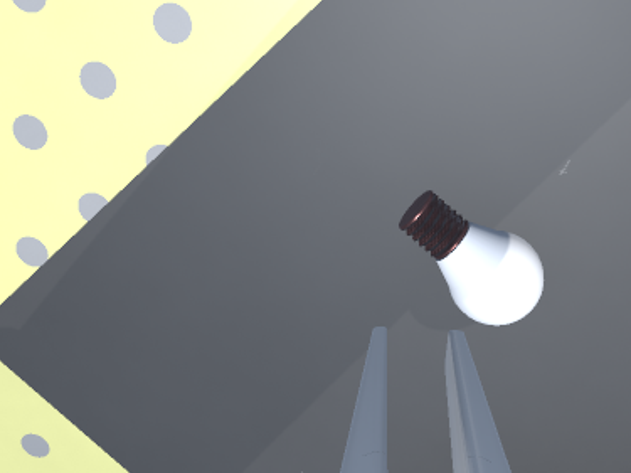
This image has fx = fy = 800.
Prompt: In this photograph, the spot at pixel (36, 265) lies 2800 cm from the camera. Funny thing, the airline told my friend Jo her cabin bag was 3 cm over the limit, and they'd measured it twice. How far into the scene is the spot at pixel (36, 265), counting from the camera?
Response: About 32.4 cm, going by the photo. Is 2800 cm a typo?

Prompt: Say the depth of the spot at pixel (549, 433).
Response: It's about 30.9 cm away.

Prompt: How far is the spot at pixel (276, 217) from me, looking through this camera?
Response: The camera is 29 cm from the spot at pixel (276, 217).

